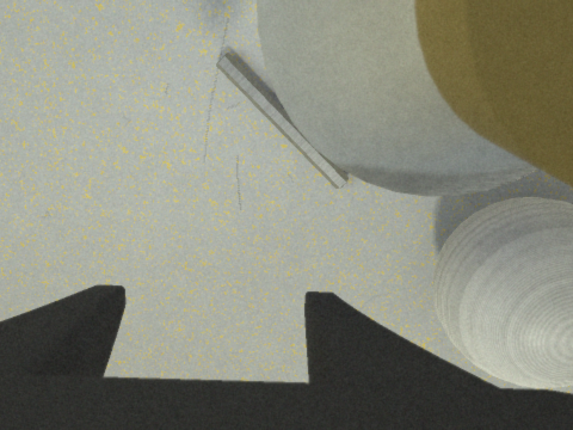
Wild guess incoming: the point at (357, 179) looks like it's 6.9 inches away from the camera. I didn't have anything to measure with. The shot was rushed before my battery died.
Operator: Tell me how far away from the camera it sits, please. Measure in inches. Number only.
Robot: 8.2
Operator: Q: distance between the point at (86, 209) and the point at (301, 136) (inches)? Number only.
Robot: 3.7
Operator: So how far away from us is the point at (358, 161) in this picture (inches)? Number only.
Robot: 3.2
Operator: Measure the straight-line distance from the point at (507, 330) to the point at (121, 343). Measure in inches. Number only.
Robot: 6.5
